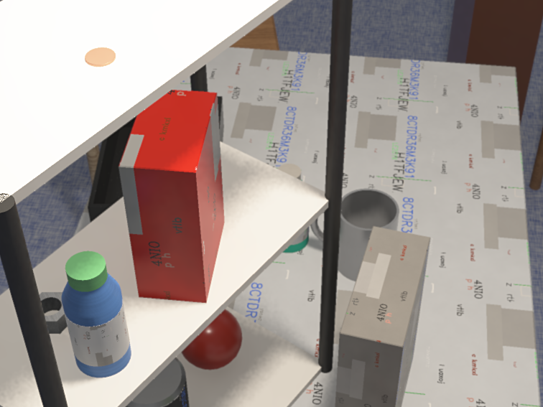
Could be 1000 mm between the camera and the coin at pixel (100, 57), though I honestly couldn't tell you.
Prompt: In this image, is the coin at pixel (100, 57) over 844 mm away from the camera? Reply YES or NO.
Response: NO

